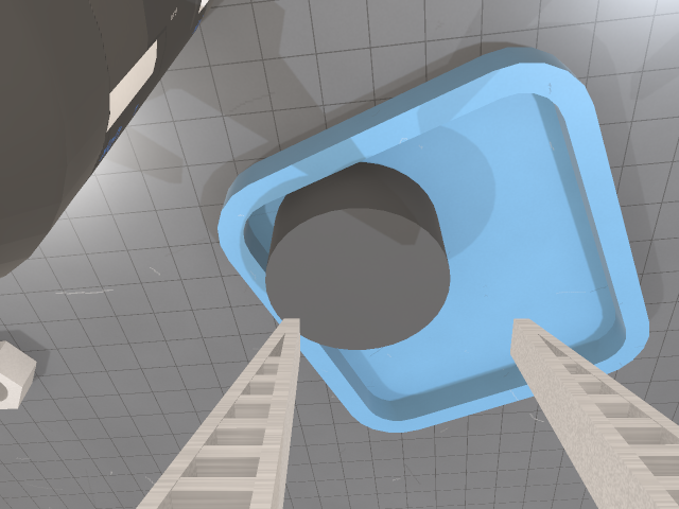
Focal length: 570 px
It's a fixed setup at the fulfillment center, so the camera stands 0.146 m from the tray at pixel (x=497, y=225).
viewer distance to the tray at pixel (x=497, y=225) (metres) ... 0.146
